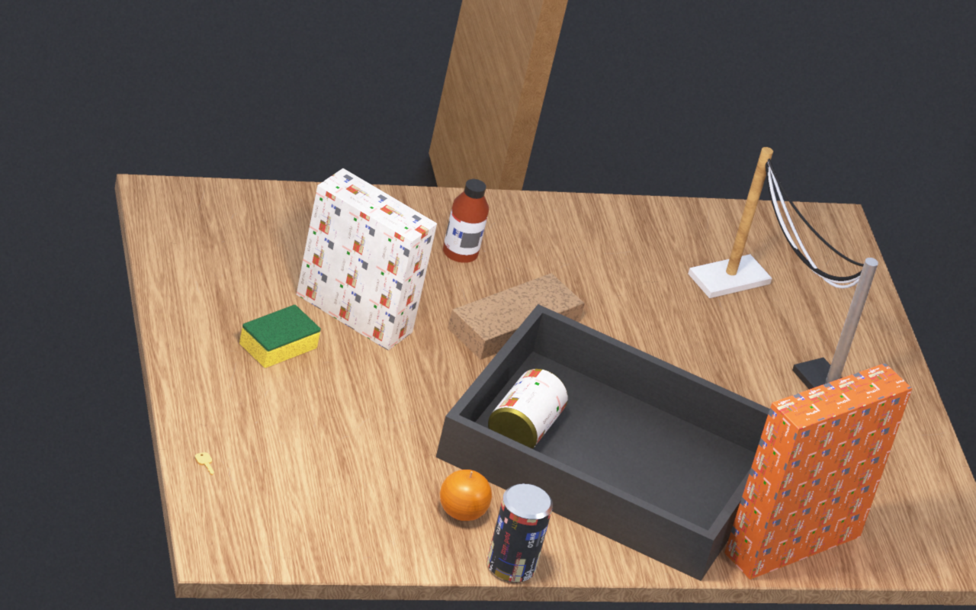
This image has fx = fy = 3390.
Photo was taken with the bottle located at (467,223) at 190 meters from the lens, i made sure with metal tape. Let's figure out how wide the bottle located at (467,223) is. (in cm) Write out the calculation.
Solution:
190 meters can't be right, so I'll go by the picture.
Depth ~ 490.5 cm
Edge pixels: (449, 216), (485, 224)
Size in the image = sqrt((485 - 449)**2 + (224 - 216)**2) = 37 px
Physical size = depth * size in the image / focal length = 490.5 * 37 / 3390 = 5.4 cm
